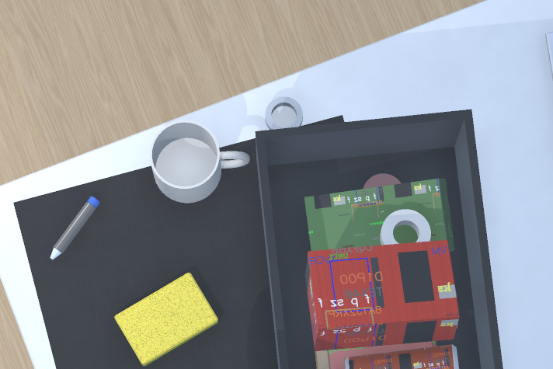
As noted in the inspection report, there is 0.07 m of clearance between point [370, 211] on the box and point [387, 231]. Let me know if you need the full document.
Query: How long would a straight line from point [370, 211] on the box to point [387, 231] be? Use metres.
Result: 0.07
